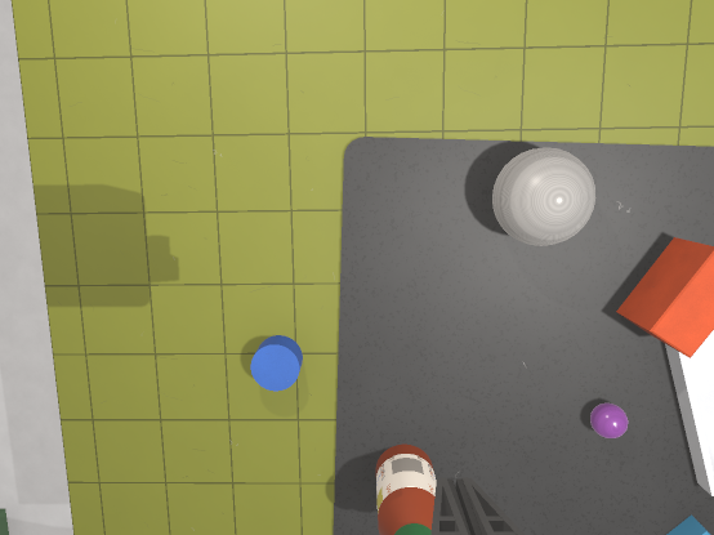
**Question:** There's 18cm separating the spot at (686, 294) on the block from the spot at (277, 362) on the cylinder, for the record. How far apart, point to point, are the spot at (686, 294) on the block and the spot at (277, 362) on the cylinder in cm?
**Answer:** 18cm

